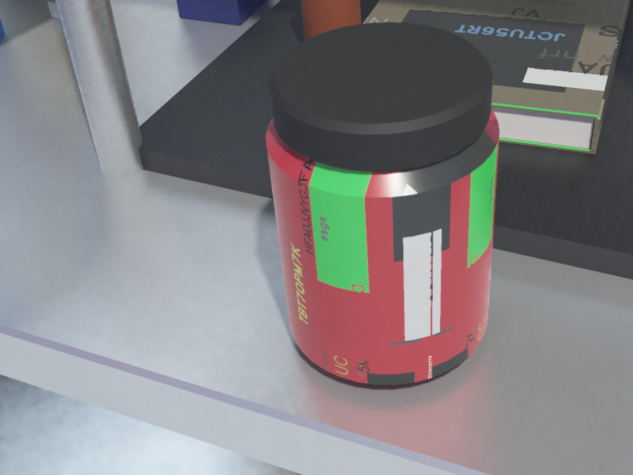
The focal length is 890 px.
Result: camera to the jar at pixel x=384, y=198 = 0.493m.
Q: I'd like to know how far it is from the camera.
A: 0.493m.
